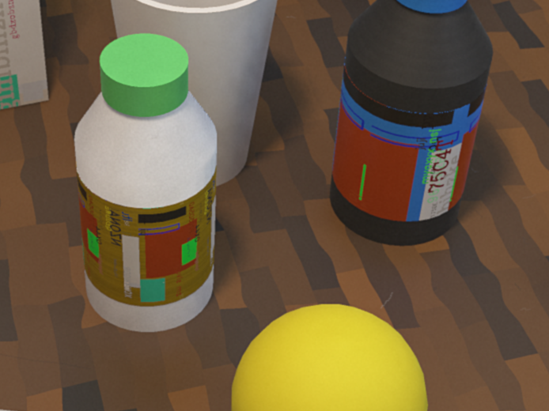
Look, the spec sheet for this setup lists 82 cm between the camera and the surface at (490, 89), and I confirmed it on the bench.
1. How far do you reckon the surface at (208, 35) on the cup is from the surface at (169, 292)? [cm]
13.7 cm
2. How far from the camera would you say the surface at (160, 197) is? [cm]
The camera is 58.5 cm from the surface at (160, 197).
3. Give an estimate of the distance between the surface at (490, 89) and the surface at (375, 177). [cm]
I get 18.1 cm.
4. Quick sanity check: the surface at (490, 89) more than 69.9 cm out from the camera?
Yes
